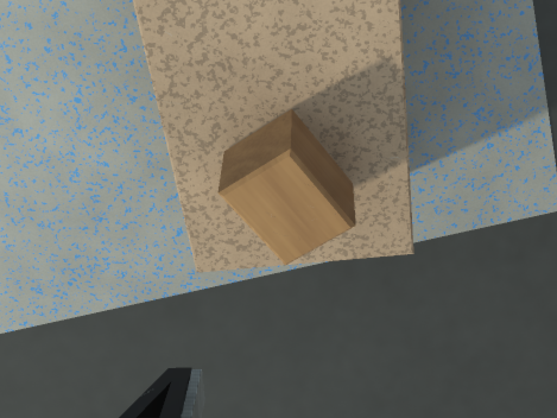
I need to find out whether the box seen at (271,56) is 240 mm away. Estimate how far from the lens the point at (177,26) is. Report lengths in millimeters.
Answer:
I'd estimate 286 mm.
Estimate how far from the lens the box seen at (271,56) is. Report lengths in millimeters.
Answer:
291 mm or so.
